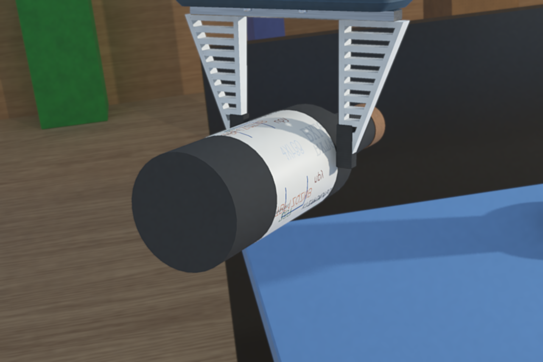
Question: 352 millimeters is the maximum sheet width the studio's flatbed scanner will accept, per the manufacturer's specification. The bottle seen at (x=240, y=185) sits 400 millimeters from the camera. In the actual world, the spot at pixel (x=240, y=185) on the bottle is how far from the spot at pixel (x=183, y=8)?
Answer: ~3167 millimeters

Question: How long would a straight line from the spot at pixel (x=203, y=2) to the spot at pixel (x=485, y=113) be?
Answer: ~792 millimeters

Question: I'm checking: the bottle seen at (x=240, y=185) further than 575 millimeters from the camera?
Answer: no

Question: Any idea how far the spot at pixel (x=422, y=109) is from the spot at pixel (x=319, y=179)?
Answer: ~738 millimeters

